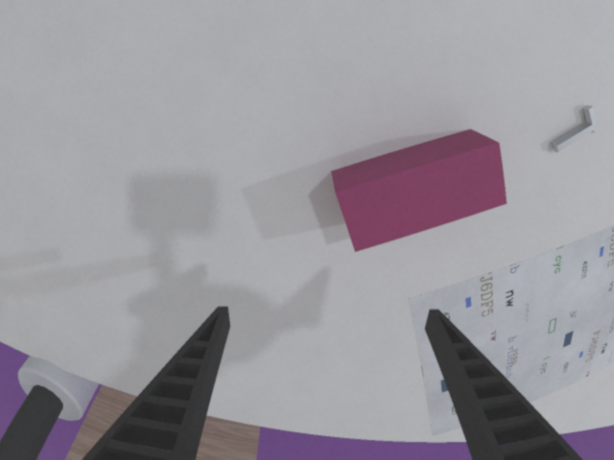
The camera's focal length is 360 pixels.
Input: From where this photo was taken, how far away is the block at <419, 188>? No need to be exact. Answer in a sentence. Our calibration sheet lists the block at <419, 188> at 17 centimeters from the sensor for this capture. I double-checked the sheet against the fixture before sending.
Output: Relative to the camera, the block at <419, 188> sits at a depth of 17 centimeters.
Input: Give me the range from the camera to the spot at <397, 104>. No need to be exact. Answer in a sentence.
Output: Measured from the camera, the spot at <397, 104> is 19 centimeters away.
